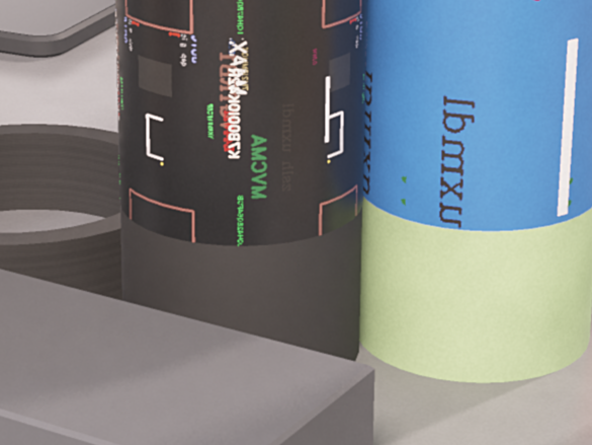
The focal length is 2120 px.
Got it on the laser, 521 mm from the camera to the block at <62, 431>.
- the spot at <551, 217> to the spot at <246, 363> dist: 132 mm
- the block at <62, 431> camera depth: 521 mm
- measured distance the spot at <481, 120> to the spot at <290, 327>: 85 mm
